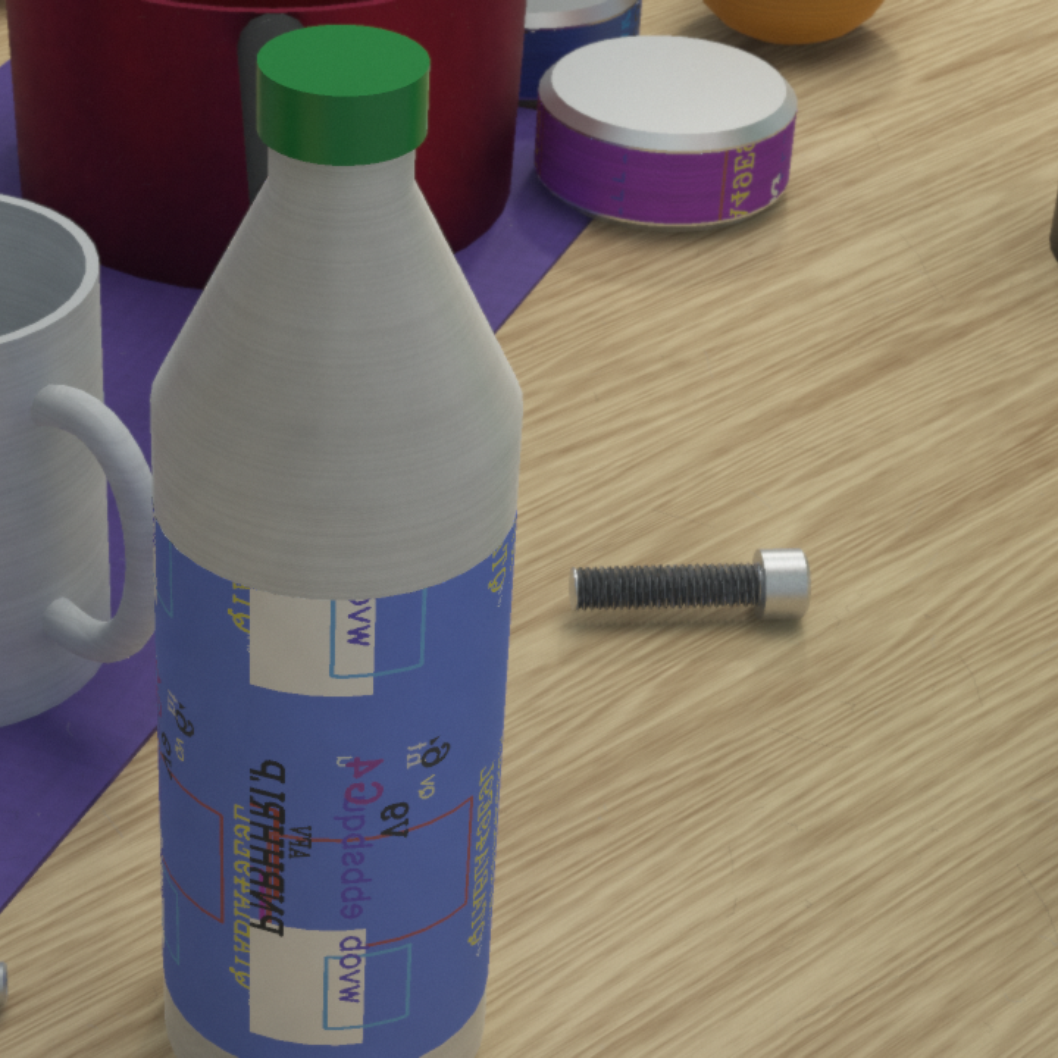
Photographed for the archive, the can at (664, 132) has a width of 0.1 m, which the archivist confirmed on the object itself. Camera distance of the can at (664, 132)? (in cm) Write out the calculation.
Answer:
Physical size ≈ 10.0 cm (as stated)
Edge pixels: (537, 124), (792, 143)
Apparent size = √((792 - 537)² + (143 - 124)²) = 256 px
Focal length ≈ 2800 px
Depth = focal length · physical size / apparent size = 2800 · 10.0 / 256 = 109.4 cm
